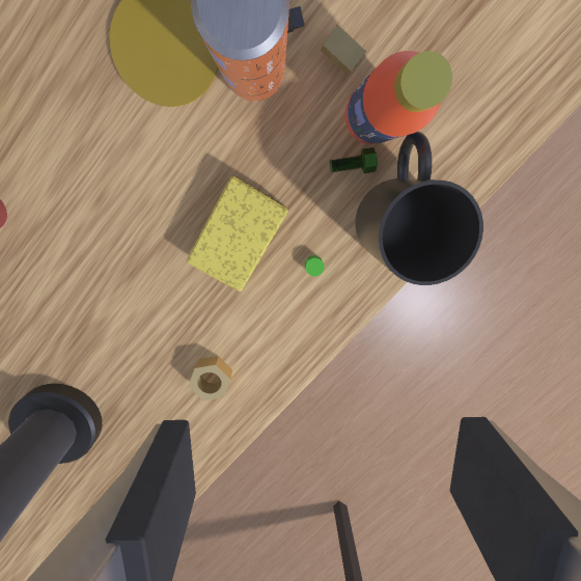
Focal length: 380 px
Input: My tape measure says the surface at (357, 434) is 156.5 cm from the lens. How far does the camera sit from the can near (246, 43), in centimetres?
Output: around 20.8 cm
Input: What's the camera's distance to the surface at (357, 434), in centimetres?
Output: 156.5 cm
